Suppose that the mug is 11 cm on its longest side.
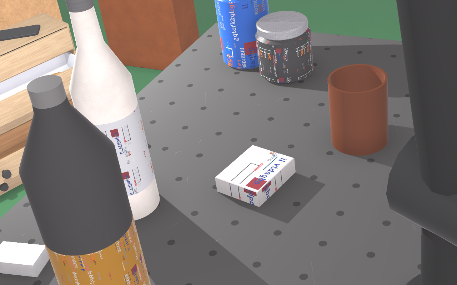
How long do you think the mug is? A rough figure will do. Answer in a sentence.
The longest visible dimension of the mug is 11 cm.

